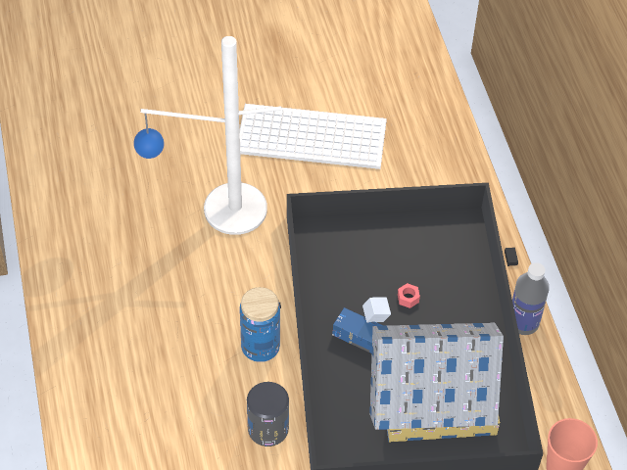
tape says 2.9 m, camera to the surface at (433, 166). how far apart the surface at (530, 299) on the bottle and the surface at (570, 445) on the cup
Roughly 0.27 m.

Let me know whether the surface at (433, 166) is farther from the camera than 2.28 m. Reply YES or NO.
YES.

